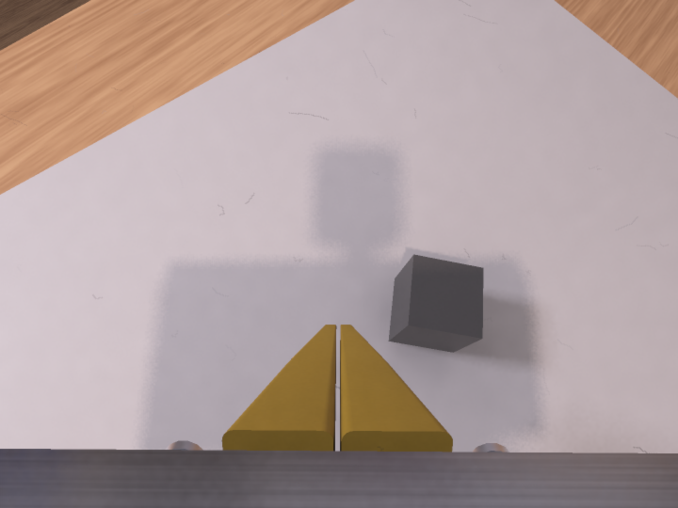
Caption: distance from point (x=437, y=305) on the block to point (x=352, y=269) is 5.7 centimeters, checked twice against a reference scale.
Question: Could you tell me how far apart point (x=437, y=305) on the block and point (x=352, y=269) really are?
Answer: 5.7 centimeters.

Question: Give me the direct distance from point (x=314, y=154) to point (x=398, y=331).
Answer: About 12.1 centimeters.

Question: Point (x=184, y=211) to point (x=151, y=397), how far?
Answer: About 9.8 centimeters.

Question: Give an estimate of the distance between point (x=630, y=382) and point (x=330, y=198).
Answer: About 19.7 centimeters.

